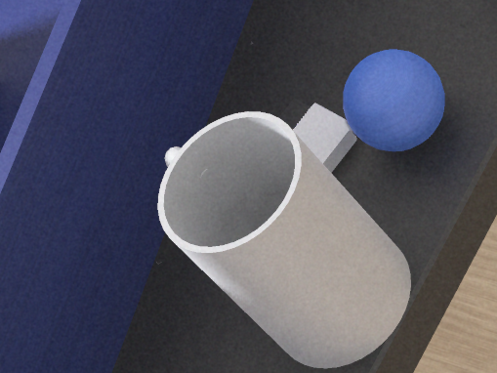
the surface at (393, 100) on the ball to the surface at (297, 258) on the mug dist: 11 cm
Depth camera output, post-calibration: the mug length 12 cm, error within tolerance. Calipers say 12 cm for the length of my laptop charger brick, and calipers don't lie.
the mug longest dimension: 12 cm
